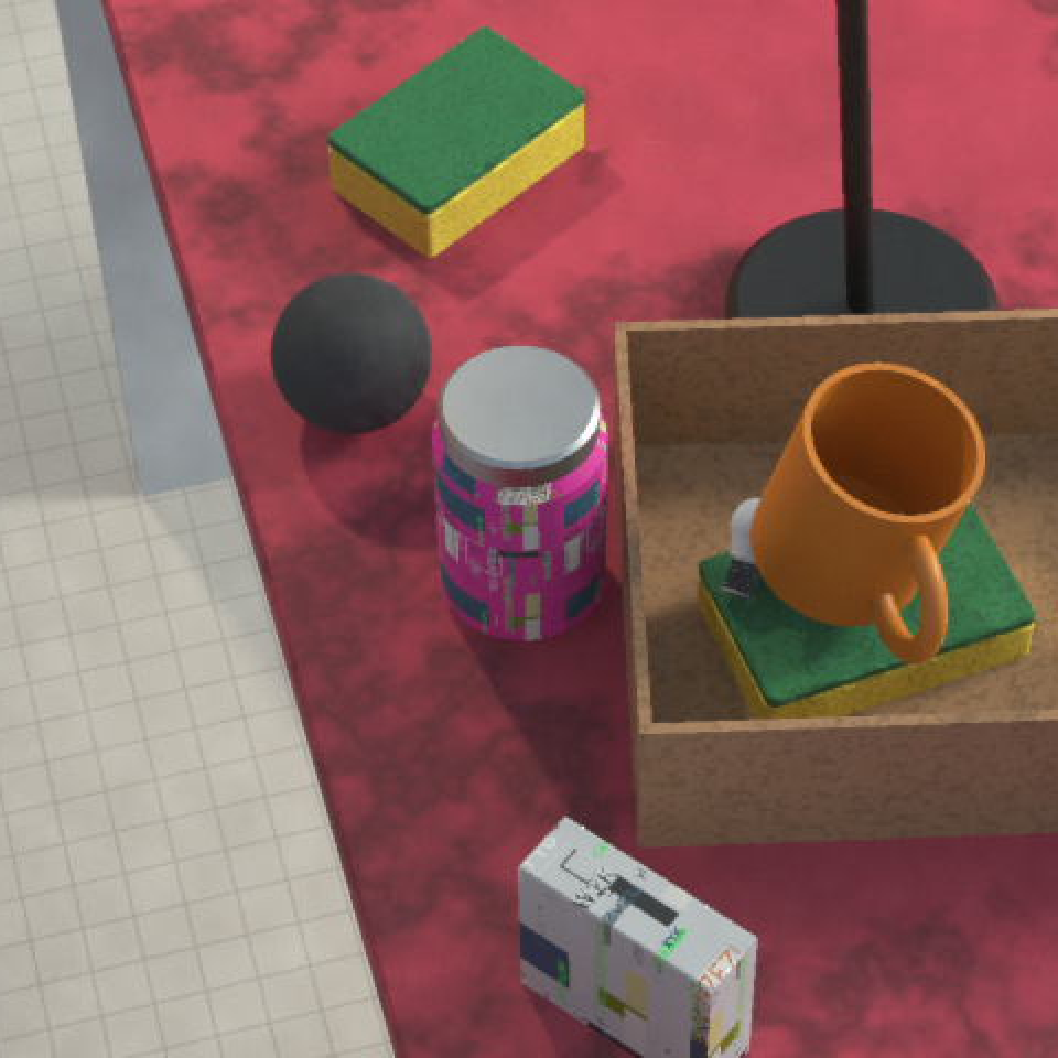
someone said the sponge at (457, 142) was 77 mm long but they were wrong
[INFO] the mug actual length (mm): 100
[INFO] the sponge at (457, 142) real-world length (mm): 105
